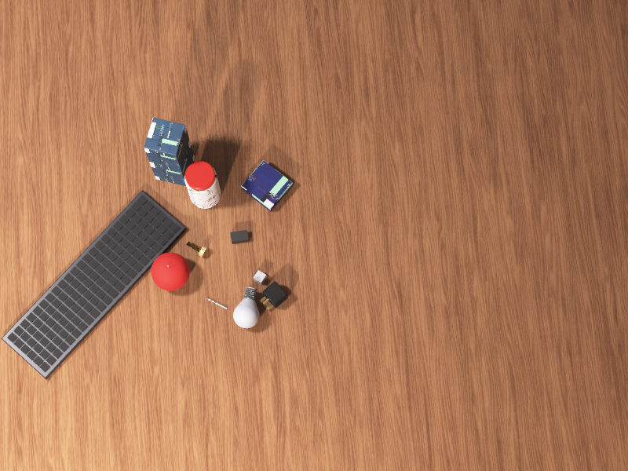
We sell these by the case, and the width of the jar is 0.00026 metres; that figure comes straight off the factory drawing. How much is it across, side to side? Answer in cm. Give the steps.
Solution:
0.00026 metres can't be right, so I'll go by the picture.
Distance ≈ 318.6 cm
Edge pixels: (188, 189), (217, 180)
Size in pixels = √((217 − 188)² + (189 − 180)²) = 30 px
Focal length ≈ 1530 px
True size = distance × size in pixels ÷ focal length = 318.6 × 30 ÷ 1530 = 6.2 cm
